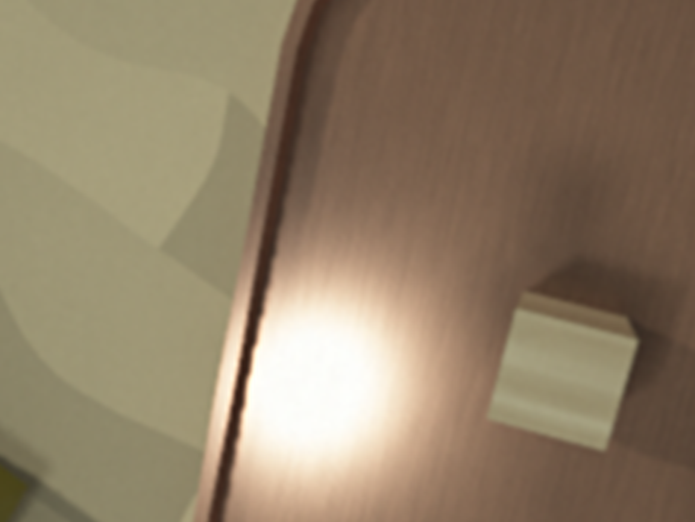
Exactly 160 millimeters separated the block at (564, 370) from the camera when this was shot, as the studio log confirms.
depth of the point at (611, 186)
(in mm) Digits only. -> 188
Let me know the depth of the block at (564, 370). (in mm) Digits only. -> 160
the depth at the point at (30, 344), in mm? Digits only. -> 228
